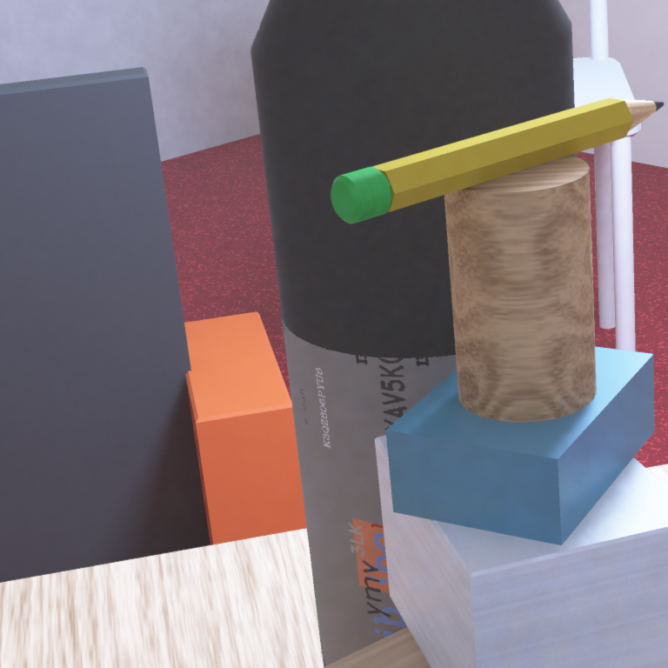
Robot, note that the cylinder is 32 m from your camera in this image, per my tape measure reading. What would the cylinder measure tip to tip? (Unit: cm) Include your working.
32 m can't be right, so I'll go by the picture.
Distance ≈ 32.2 cm
Endpoints: (516, 173), (533, 421)
Size in the image = √((533 - 516)² + (421 - 173)²) = 249 px
Focal length ≈ 1470 px
Physical size = distance · size in the image / focal length = 32.2 · 249 / 1470 = 5.5 cm
